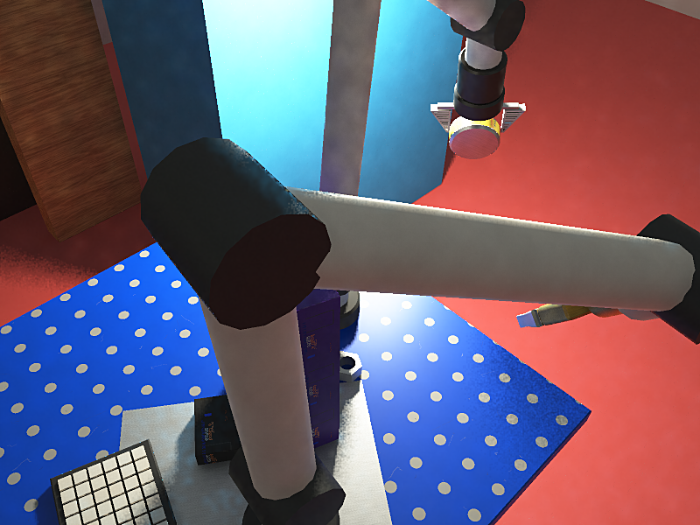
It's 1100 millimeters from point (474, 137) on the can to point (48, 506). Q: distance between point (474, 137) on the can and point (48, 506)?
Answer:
1100 millimeters
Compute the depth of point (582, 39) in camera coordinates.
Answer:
4246 millimeters
